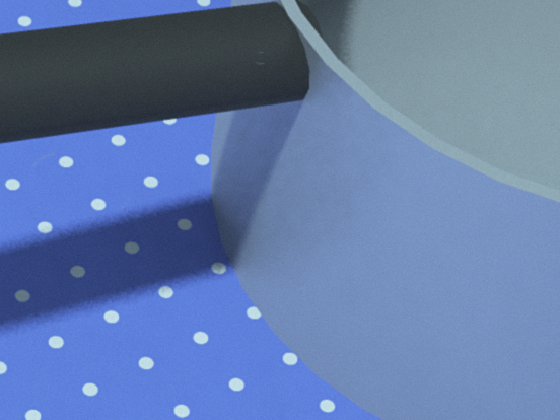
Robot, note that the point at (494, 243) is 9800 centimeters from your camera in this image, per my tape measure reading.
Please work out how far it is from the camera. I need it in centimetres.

About 51 centimeters, going by the photo. Is 9800 centimeters a typo?

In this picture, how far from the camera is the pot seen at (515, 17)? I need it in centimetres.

66 centimeters

